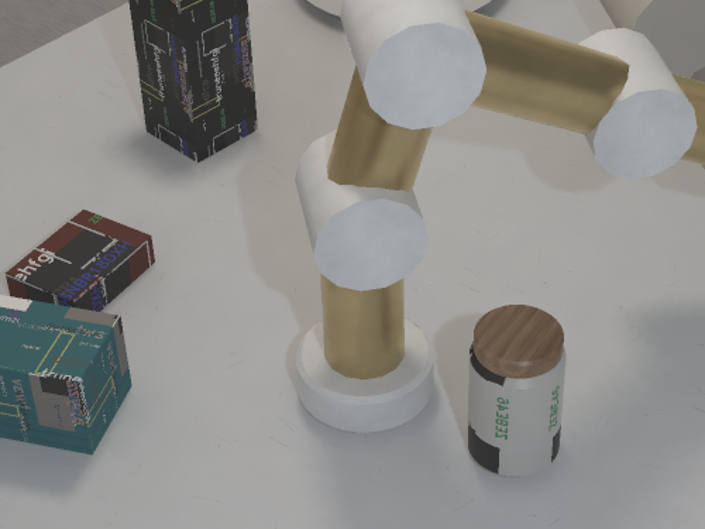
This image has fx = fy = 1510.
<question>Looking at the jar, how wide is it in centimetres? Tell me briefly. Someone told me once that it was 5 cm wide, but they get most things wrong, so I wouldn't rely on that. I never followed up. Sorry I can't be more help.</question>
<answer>Probably around 6.2 cm.</answer>
